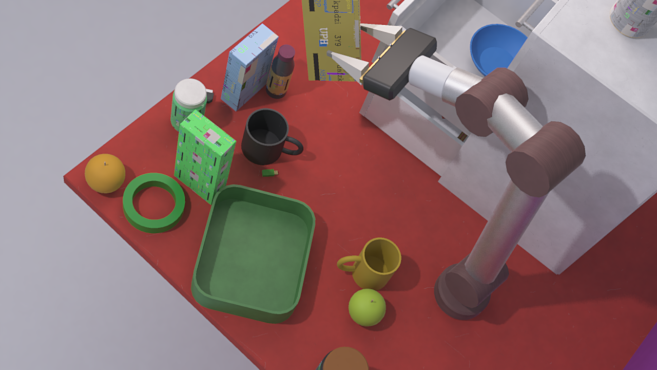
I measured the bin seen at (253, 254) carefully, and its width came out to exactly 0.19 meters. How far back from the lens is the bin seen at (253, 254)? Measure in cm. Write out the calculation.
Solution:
Physical size = 19.0 cm, as given
Opposite edges: (201, 241), (306, 267)
Size in pixels = √((306 − 201)² + (267 − 241)²) = 108 px
Focal length ≈ 910 px
Distance = focal length × physical size / size in pixels = 910 × 19.0 / 108 = 160.1 cm
